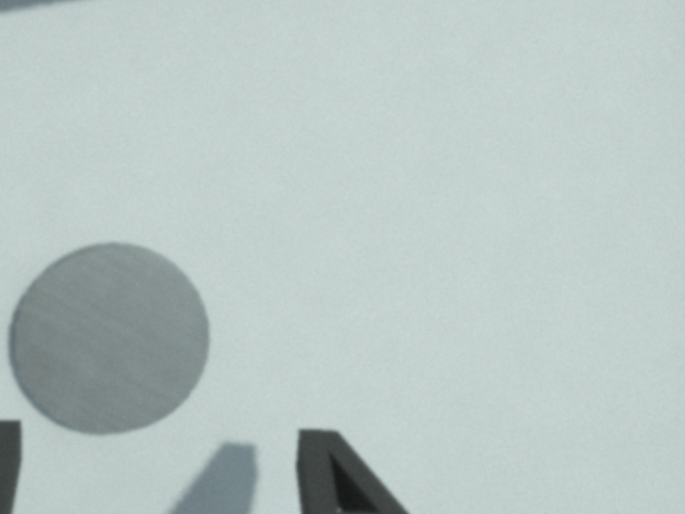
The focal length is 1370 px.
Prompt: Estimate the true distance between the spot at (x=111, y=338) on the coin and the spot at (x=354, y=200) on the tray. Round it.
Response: 0.03 m

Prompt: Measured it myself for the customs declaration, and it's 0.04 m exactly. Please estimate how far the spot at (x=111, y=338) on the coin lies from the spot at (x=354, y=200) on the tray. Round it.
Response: 0.04 m

